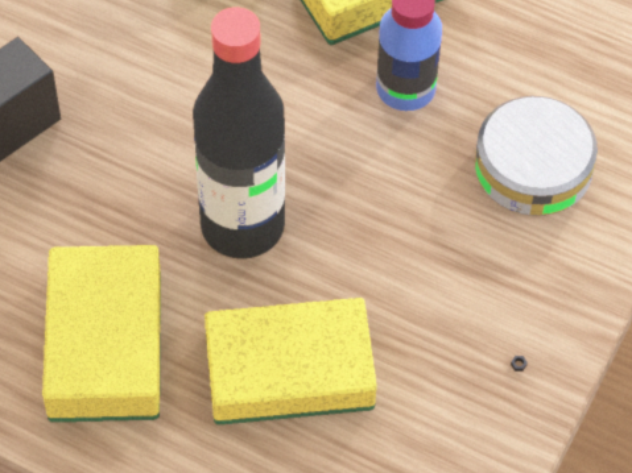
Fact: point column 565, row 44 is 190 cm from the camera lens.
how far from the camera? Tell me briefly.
Using the given value, 190 cm.

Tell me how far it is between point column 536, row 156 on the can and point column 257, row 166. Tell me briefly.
27 cm

